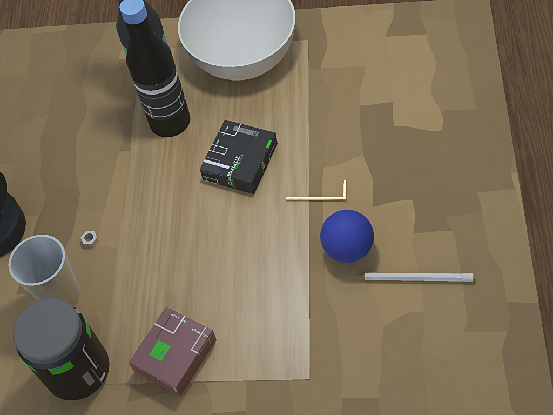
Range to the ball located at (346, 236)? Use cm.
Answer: approx. 109.8 centimeters
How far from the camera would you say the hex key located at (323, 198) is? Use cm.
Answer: approx. 119.8 centimeters
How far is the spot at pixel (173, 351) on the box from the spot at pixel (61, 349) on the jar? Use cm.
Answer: approx. 14.5 centimeters
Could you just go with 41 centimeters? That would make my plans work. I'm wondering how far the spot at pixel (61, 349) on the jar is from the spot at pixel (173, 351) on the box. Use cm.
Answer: approx. 14.5 centimeters
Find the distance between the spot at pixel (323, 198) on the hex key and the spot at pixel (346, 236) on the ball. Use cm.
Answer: approx. 11.3 centimeters
